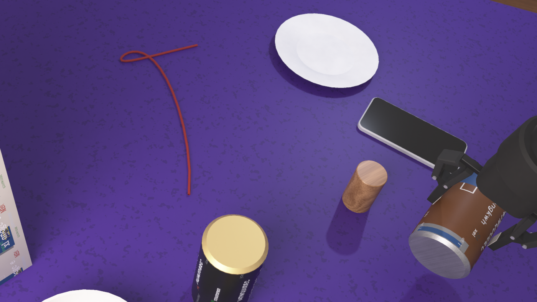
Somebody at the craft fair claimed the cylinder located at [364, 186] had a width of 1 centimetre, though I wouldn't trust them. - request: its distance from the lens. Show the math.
True span ≈ 4.0 cm
Edges: (350, 178), (378, 194)
Apparent span = √((378 - 350)² + (194 - 178)²) = 32 px
Focal length ≈ 580 px
Distance from the camera = focal length · true span / apparent span = 580 · 4.0 / 32 = 72.5 cm
